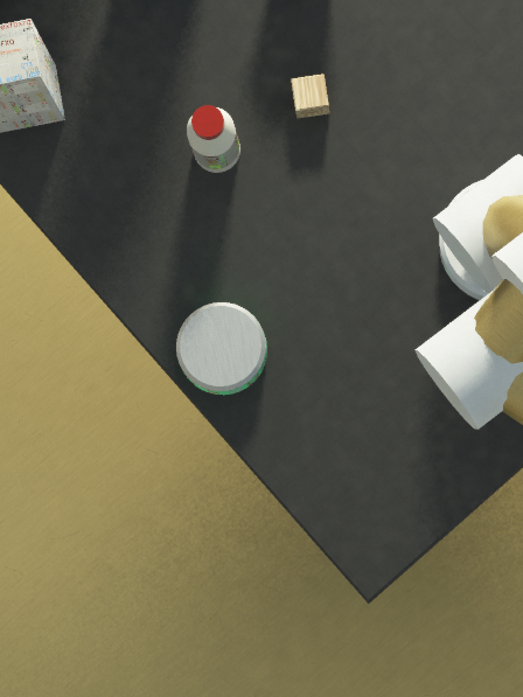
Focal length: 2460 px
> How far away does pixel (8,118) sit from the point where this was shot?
2.36 m
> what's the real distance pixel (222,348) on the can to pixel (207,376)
0.03 m
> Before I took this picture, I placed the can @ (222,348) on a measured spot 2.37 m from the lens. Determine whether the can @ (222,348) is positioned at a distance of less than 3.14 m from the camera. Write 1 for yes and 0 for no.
1
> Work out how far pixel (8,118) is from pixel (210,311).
0.28 m
